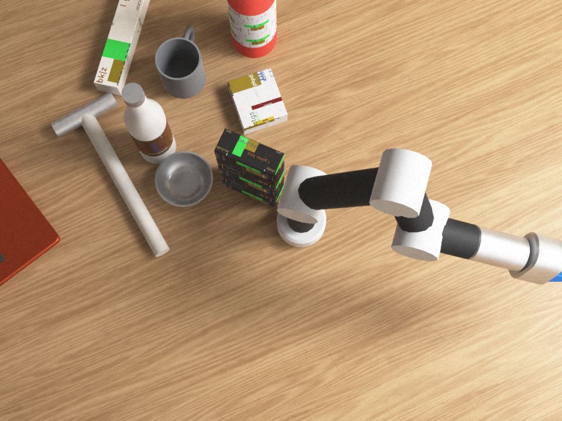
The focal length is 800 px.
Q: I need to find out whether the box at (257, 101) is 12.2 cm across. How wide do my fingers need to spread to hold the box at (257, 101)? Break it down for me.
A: Depth ≈ 131.0 cm
Edges: (235, 108), (279, 93)
Apparent size = √((279 − 235)² + (108 − 93)²) = 46 px
Physical size = depth × apparent size ÷ focal length = 131.0 × 46 ÷ 800 = 7.5 cm
